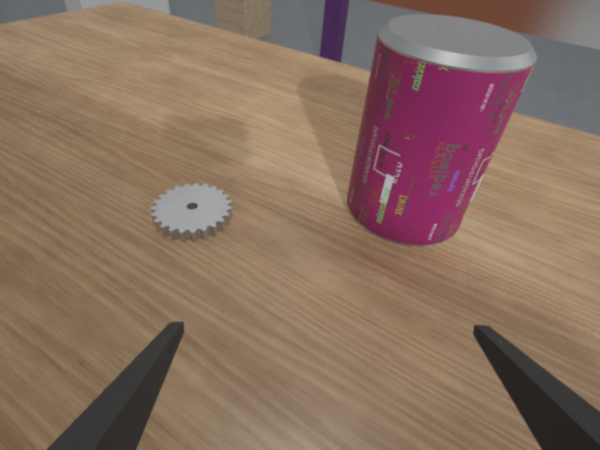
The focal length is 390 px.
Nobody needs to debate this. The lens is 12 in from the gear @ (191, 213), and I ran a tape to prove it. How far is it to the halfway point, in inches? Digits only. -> 6
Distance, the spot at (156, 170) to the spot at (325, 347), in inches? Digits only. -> 9.2
